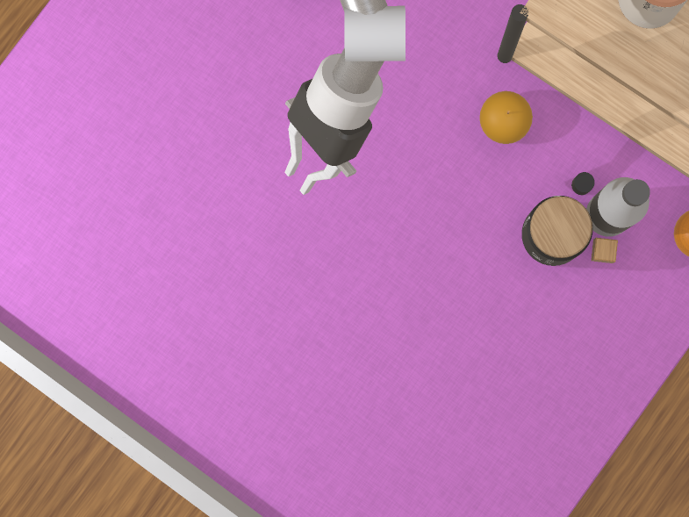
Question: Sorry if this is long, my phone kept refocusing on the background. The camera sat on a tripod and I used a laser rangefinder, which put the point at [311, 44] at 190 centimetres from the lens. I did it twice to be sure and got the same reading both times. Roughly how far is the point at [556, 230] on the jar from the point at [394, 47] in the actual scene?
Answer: 43 centimetres.

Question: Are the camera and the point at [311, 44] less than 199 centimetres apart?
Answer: Yes.

